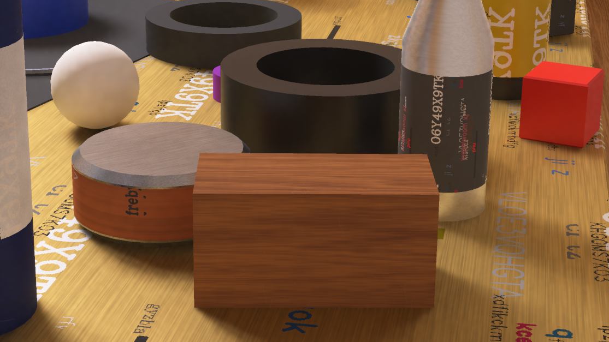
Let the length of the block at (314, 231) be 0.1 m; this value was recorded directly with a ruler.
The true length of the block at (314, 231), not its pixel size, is 0.1 m.
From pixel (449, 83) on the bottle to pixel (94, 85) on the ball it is 0.22 m.
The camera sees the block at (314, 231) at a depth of 0.54 m.
